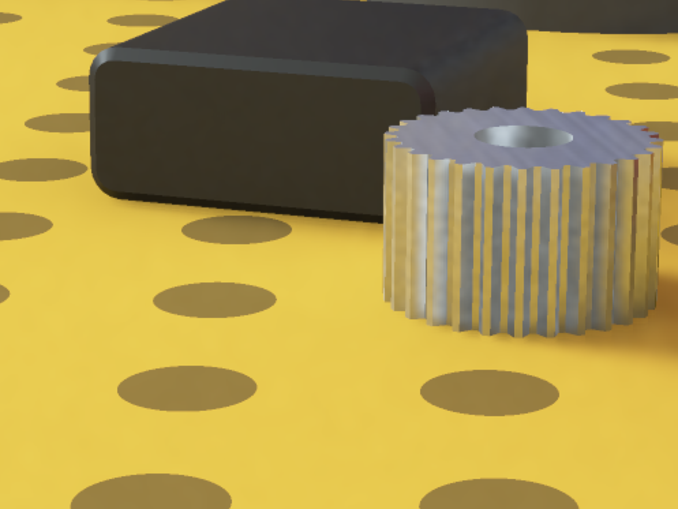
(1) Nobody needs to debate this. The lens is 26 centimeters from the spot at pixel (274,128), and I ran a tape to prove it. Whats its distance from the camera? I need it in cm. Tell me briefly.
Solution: The answer is 26 centimeters.
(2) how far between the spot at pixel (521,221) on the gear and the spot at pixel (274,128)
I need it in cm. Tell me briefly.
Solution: Straight line: 5.2 centimeters.
